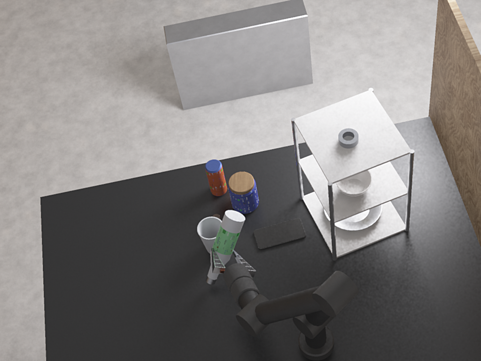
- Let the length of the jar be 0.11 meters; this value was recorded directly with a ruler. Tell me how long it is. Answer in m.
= 0.11
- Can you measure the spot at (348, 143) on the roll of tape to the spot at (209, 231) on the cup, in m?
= 0.46
